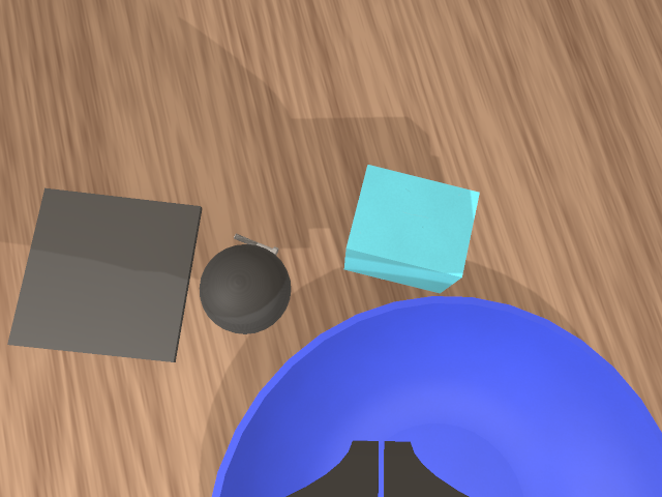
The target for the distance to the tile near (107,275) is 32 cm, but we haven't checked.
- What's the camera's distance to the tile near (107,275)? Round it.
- 27 cm
